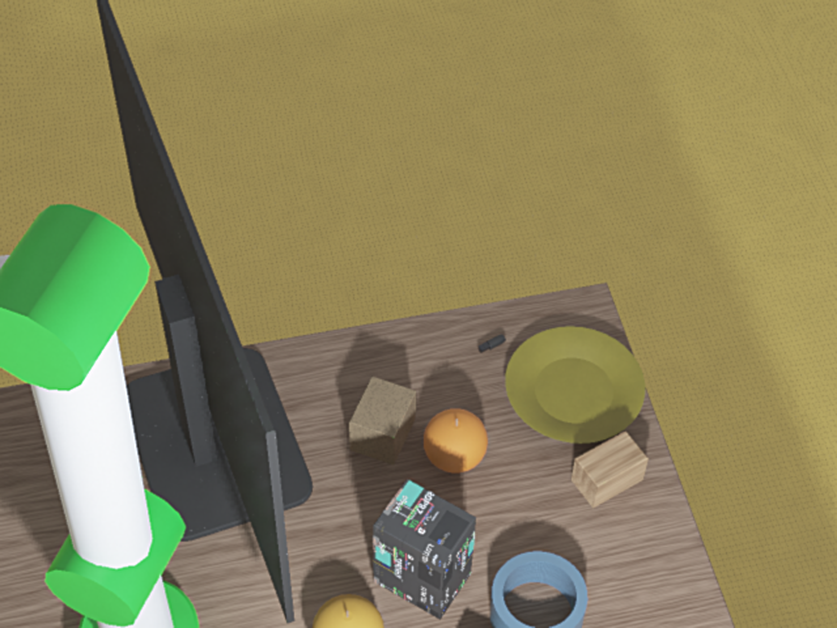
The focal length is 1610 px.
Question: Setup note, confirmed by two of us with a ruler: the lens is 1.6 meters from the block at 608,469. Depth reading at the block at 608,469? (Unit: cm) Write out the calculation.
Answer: Depth ≈ 160.0 cm (as stated)
So the depth is 160.0 cm.
